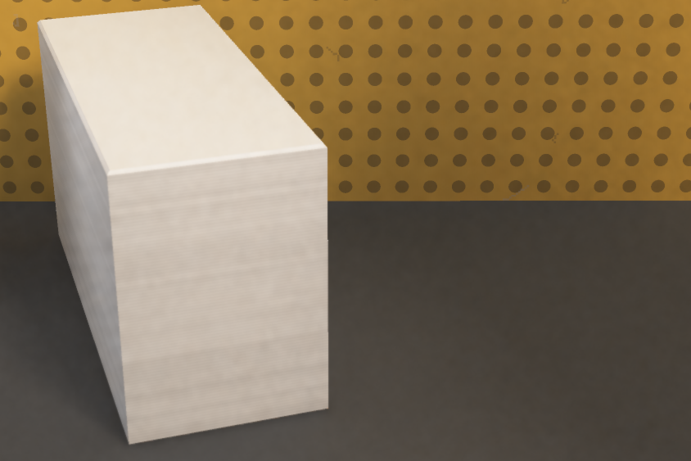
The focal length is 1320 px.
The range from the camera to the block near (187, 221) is 257mm.
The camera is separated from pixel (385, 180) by 384mm.
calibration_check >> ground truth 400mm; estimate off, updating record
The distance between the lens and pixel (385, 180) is 400mm.
